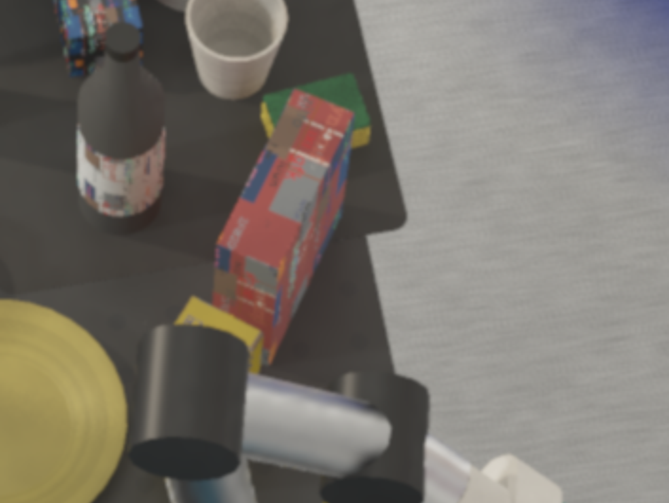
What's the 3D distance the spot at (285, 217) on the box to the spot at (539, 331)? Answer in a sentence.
The straight-line distance between the spot at (285, 217) on the box and the spot at (539, 331) is 119 cm.
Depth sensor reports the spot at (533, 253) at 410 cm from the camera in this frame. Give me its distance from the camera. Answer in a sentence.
Relative to the camera, the spot at (533, 253) sits at a depth of 410 cm.
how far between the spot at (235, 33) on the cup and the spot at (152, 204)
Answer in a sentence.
Taking depth into account, the spot at (235, 33) on the cup and the spot at (152, 204) are 19 cm apart.
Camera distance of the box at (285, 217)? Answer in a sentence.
The box at (285, 217) sits 298 cm from the camera.
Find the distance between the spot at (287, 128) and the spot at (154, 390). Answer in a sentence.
As the crow flies, the spot at (287, 128) to the spot at (154, 390) is 62 cm.
